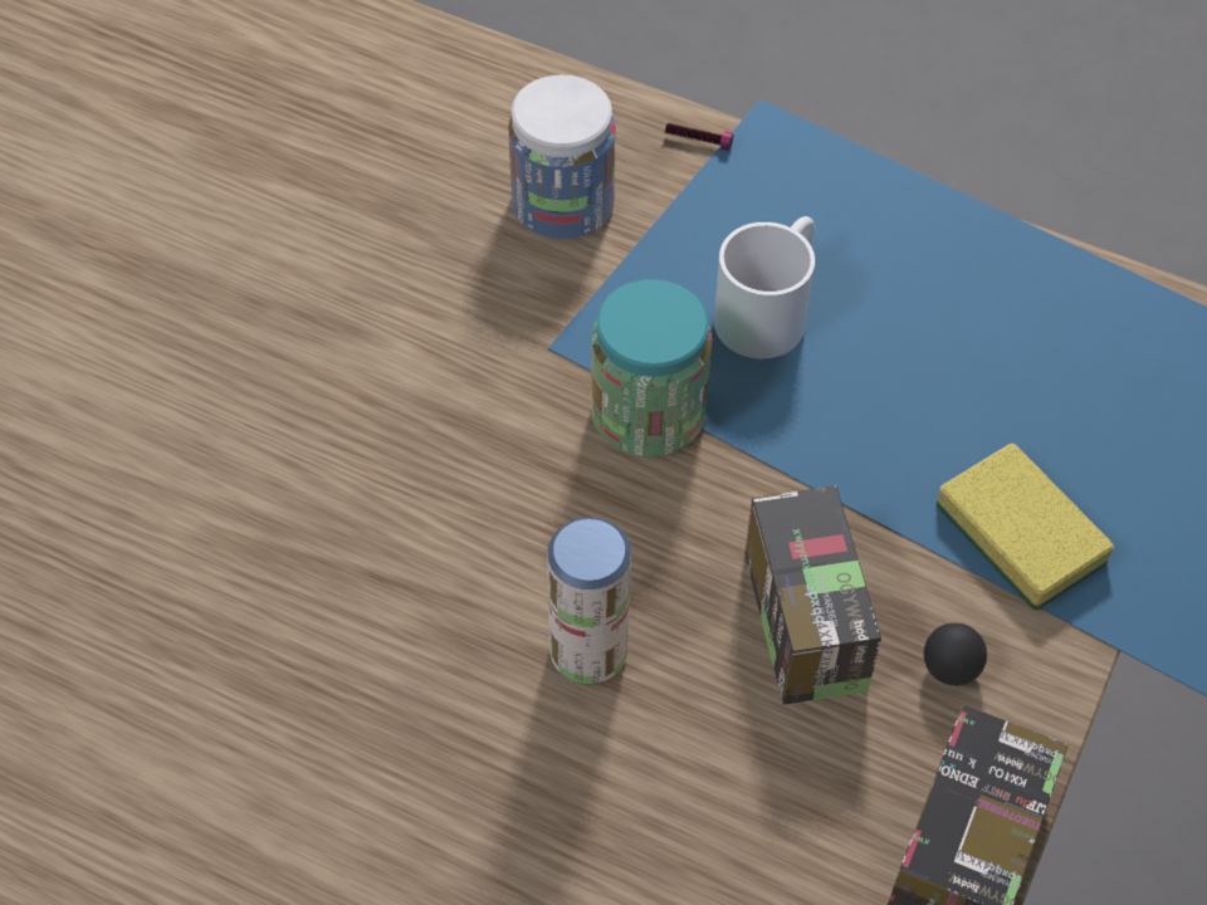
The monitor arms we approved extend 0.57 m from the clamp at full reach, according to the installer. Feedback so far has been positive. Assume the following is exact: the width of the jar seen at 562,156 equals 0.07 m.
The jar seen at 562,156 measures 0.07 m across.
